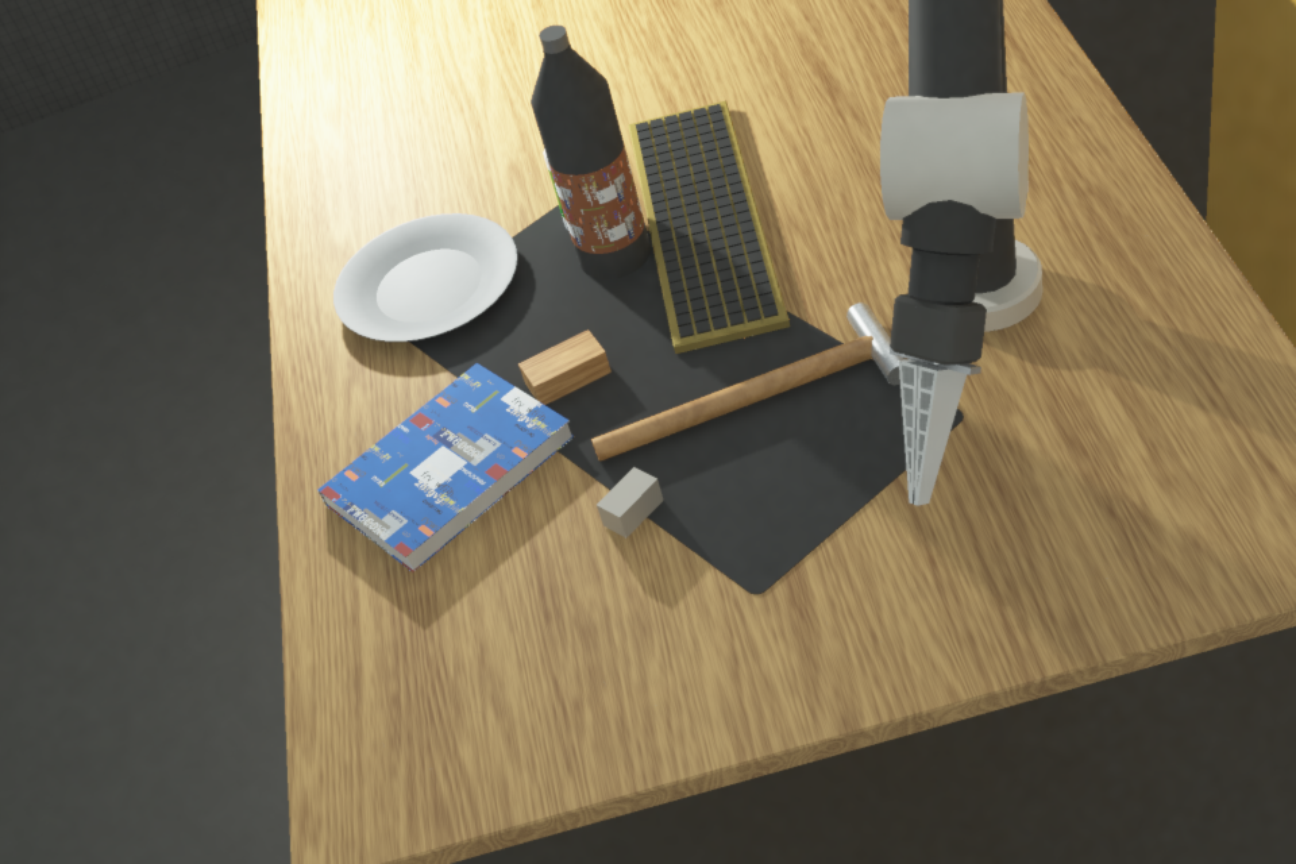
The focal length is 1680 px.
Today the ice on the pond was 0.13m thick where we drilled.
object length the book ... 0.23m
